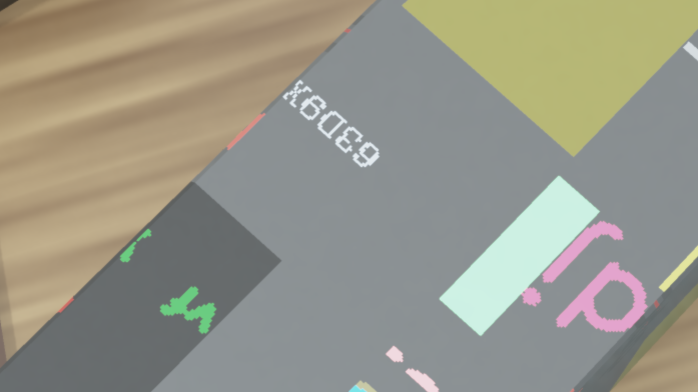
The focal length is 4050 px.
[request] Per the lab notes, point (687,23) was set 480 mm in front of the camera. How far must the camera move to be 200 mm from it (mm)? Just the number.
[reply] 280
